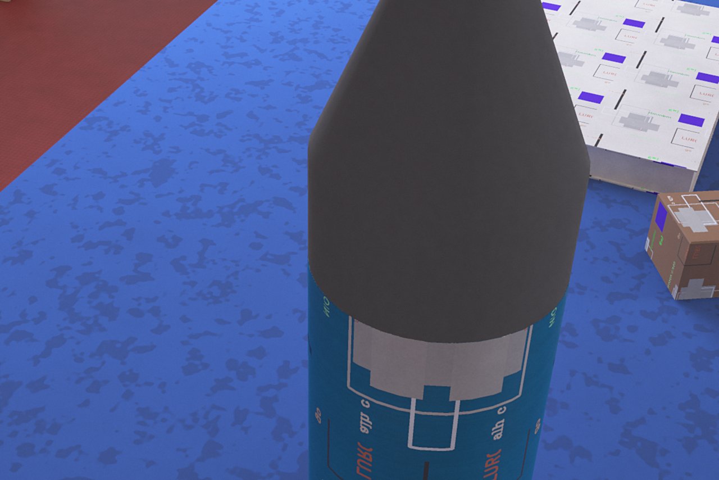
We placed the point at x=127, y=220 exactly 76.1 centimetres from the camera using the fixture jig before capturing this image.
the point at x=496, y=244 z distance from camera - 33.7 centimetres
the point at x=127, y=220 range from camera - 76.1 centimetres
